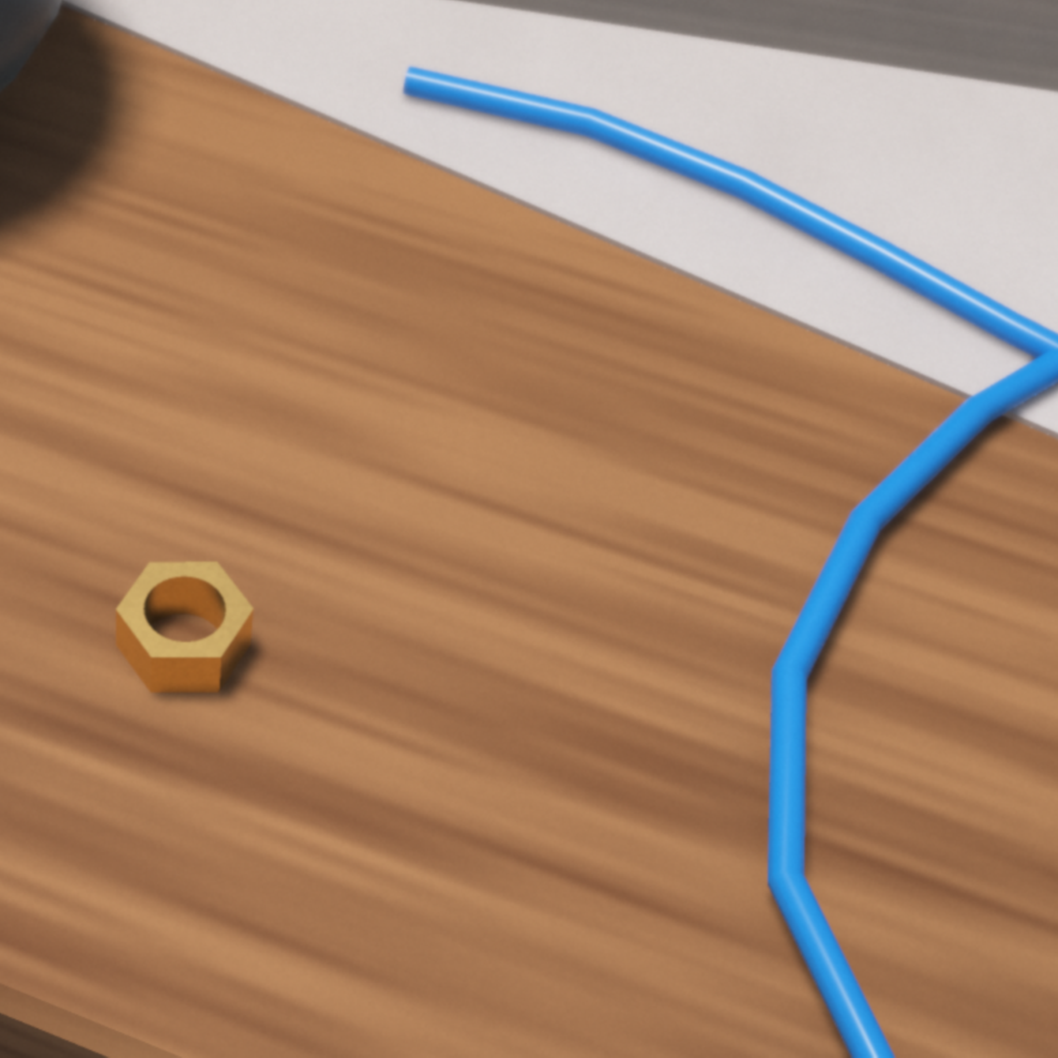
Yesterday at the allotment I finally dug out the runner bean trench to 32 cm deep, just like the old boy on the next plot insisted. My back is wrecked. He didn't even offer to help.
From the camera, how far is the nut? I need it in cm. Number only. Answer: 27.5
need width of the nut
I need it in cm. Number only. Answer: 1.4
